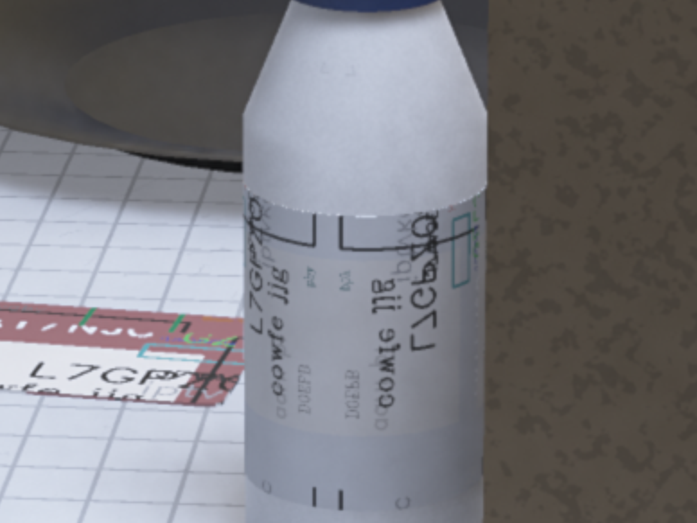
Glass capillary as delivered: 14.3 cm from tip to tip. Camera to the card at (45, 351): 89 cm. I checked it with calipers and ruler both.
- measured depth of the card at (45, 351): 89 cm.
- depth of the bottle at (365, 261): 77.3 cm.
